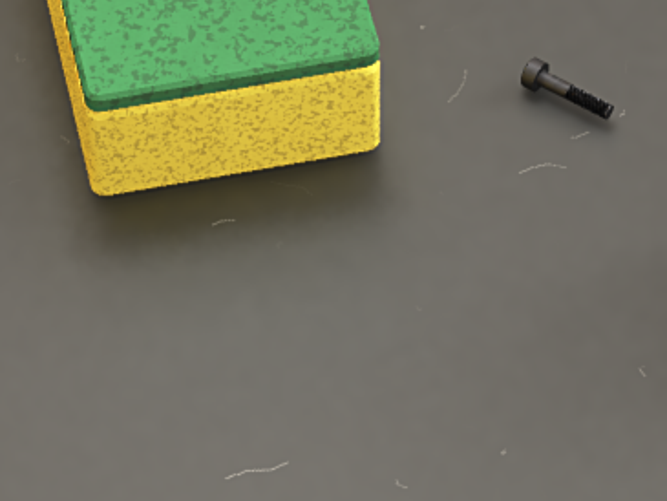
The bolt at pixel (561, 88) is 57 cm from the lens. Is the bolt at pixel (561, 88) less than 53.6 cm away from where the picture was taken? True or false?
false
